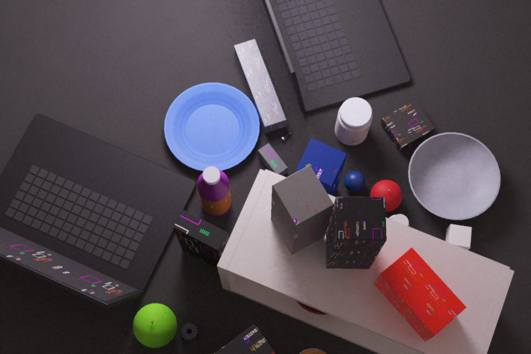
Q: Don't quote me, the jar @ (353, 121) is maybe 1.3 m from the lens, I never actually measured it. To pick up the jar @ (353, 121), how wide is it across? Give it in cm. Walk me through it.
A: Distance ≈ 157.5 cm
Edge pixels: (337, 116), (369, 126)
Span in pixels = √((369 - 337)² + (126 - 116)²) = 34 px
Focal length ≈ 830 px
Real span = distance × span in pixels / focal length = 157.5 × 34 / 830 = 6.5 cm
